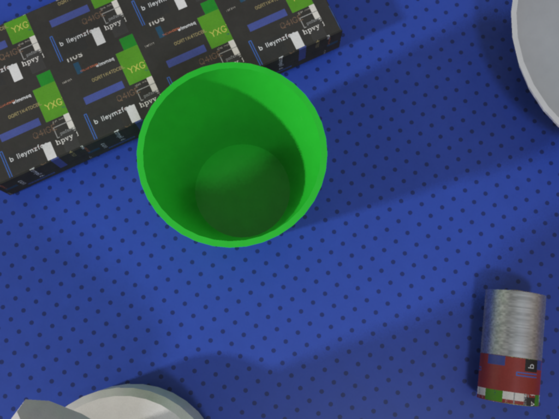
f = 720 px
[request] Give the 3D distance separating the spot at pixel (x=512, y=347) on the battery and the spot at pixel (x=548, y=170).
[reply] 117 mm
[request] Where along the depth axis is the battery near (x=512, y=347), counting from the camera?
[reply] 388 mm
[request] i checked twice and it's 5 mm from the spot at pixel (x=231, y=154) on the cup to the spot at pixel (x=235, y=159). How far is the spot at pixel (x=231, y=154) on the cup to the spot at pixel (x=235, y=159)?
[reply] 5 mm
